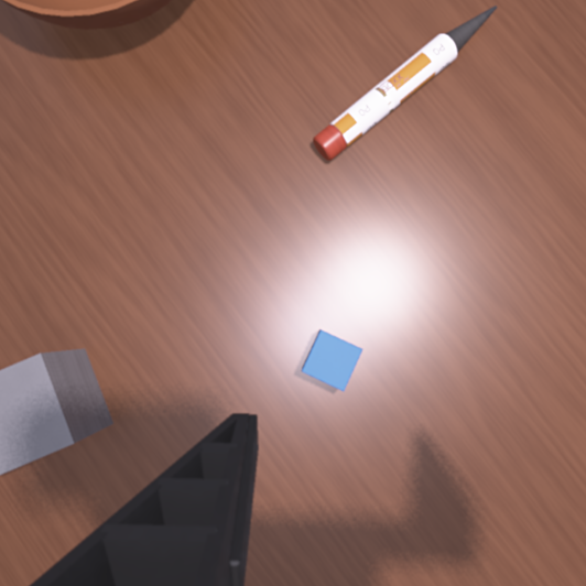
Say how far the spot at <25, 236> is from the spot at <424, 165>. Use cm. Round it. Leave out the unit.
26

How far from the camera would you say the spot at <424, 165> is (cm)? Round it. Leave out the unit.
31

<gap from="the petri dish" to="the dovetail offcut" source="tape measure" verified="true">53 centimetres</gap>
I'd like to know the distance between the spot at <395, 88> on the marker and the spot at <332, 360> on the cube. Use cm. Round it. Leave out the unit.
17

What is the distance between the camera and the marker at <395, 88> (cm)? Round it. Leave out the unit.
29

